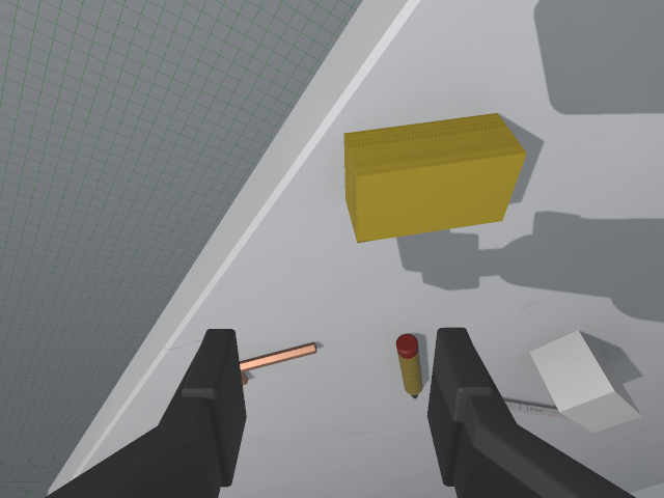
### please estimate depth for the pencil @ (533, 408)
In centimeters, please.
The camera is 37.3 centimeters from the pencil @ (533, 408).

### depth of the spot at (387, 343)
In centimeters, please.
I'd estimate 25.7 centimeters.

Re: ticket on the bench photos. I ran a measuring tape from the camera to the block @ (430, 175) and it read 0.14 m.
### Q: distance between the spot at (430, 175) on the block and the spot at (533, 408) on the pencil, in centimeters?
It comes to 32.9 centimeters.

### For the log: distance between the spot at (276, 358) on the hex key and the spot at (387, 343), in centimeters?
I get 6.7 centimeters.

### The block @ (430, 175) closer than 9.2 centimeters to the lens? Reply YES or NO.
NO.

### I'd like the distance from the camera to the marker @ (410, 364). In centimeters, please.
The depth is 26.6 centimeters.

